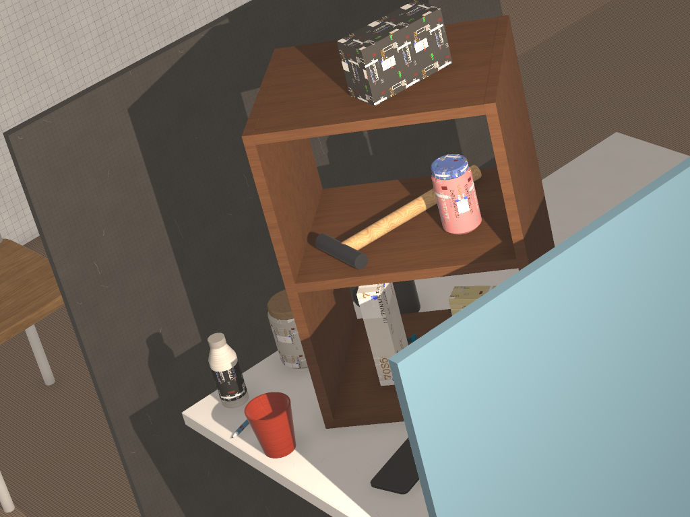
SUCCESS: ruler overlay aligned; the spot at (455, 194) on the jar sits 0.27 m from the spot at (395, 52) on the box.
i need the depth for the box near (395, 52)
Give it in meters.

The camera is separated from the box near (395, 52) by 2.92 m.

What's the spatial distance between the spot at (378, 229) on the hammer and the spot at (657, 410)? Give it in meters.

The segment joining the spot at (378, 229) on the hammer and the spot at (657, 410) has a length of 0.54 m.

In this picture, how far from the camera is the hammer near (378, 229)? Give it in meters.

The z-distance from the camera to the hammer near (378, 229) is 3.13 m.

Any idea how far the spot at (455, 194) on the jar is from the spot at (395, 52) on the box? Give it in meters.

The direct distance between the spot at (455, 194) on the jar and the spot at (395, 52) on the box works out to 0.27 m.

